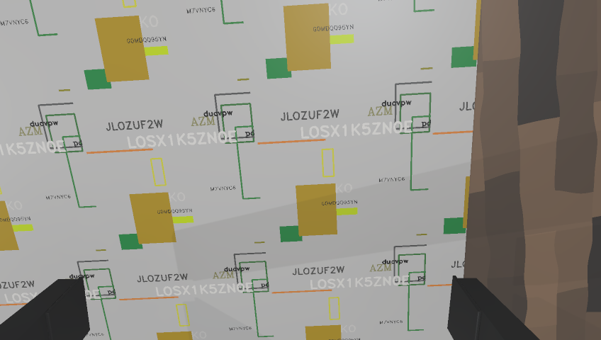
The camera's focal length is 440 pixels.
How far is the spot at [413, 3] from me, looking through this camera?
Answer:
12.3cm
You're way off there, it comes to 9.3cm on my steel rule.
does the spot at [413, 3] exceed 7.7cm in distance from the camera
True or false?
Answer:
True
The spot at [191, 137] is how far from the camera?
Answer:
10.3cm
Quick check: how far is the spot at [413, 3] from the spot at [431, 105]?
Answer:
2.2cm
